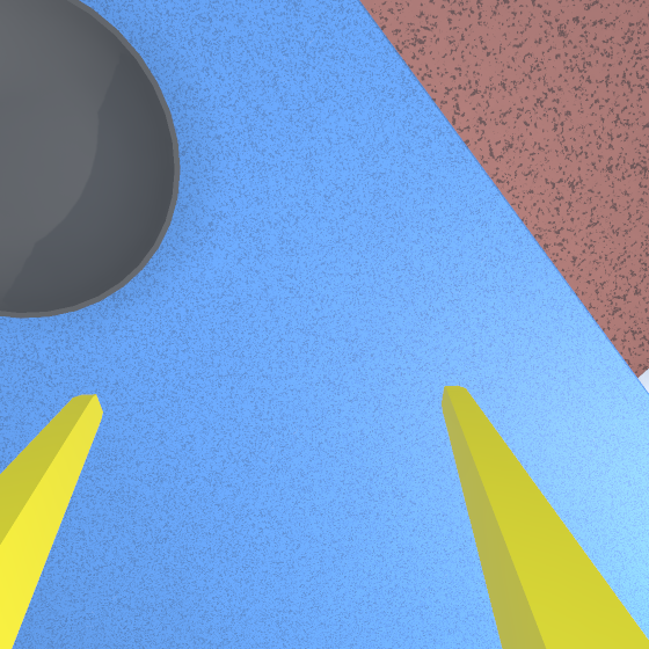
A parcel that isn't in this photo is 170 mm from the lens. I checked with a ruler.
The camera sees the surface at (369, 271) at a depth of 336 mm.
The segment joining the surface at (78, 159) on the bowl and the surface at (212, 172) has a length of 77 mm.
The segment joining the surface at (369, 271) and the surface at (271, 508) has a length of 186 mm.
